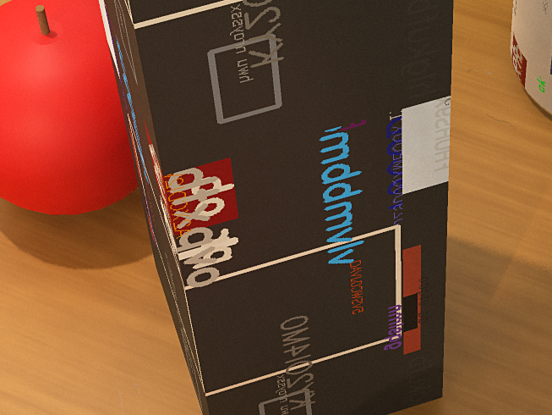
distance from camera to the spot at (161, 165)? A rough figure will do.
About 15 in.
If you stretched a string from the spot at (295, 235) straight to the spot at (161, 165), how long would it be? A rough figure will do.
About 2 in.
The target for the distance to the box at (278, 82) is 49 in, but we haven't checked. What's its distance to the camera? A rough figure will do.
About 14 in.
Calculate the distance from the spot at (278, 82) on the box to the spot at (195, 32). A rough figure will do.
About 1 in.
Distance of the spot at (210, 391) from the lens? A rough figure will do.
About 18 in.
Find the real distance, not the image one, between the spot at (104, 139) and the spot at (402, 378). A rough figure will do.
About 4 in.
